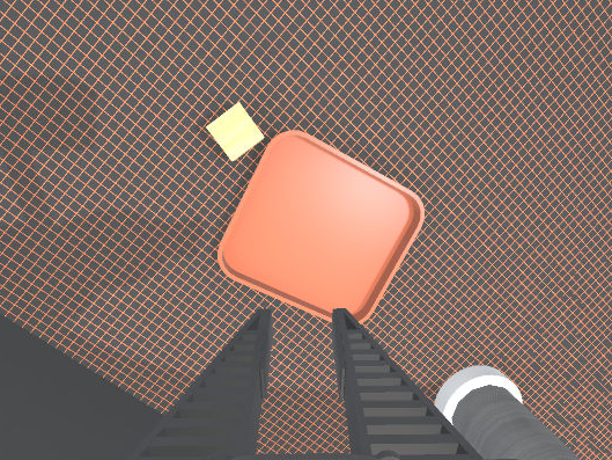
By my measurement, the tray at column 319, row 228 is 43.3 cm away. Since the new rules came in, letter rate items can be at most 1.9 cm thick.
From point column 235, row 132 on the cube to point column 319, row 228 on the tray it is 15.4 cm.
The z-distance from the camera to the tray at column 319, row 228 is 43.3 cm.
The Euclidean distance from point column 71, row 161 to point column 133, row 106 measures 9.3 cm.
